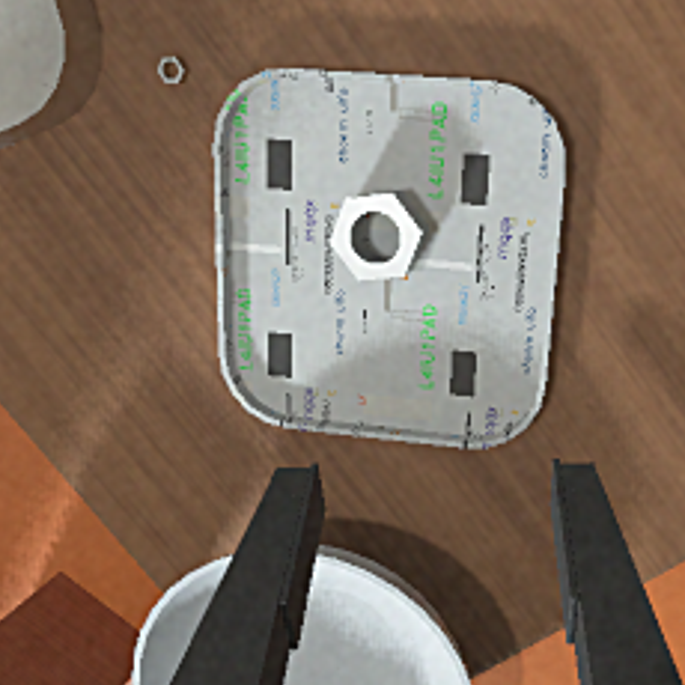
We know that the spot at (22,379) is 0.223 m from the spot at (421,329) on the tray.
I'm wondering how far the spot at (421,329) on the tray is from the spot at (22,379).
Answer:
0.223 m
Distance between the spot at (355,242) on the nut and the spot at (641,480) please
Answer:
0.182 m
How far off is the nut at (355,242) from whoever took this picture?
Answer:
0.365 m
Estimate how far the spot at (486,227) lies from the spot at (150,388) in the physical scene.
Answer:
0.199 m
